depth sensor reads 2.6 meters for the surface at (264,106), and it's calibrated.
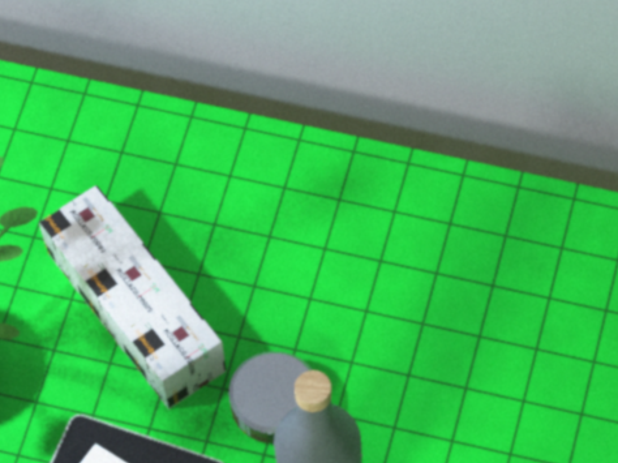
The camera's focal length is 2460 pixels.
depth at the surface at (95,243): 2.33 meters
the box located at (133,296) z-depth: 2.3 meters
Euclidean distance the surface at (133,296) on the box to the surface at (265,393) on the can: 0.15 meters
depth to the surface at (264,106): 2.6 meters
